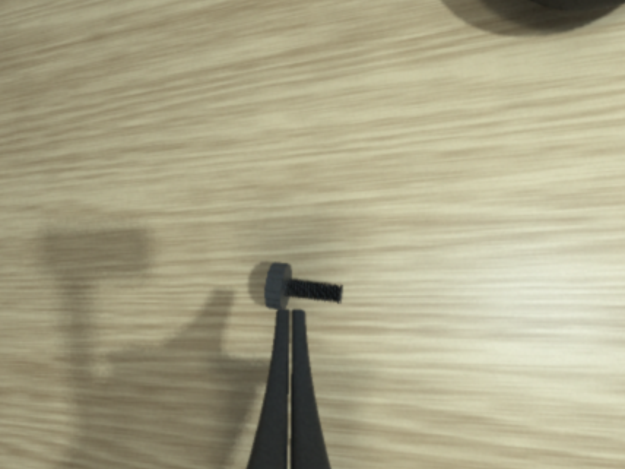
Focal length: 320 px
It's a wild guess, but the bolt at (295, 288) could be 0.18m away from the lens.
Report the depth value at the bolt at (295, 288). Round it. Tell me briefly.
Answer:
Measured from the camera, the bolt at (295, 288) is 0.19m away.
